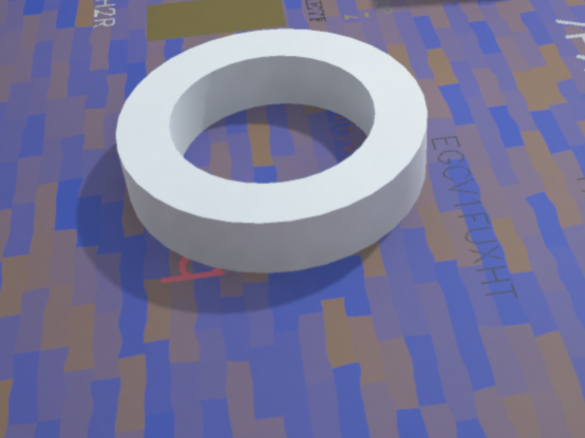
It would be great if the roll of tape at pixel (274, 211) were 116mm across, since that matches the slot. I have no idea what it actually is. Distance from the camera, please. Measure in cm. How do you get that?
Physical size ≈ 10.7 cm
Edge pixels: (121, 163), (425, 138)
Apparent size = √((425 - 121)² + (163 - 138)²) = 305 px
Focal length ≈ 960 px
Depth = focal length × physical size / apparent size = 960 × 10.7 / 305 = 33.7 cm
